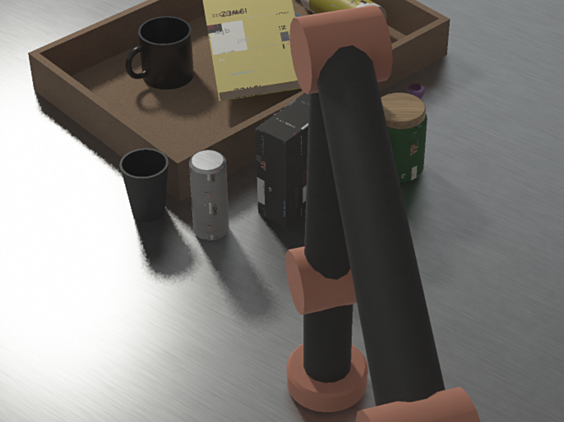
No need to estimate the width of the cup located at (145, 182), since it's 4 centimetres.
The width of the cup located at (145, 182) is 4 centimetres.
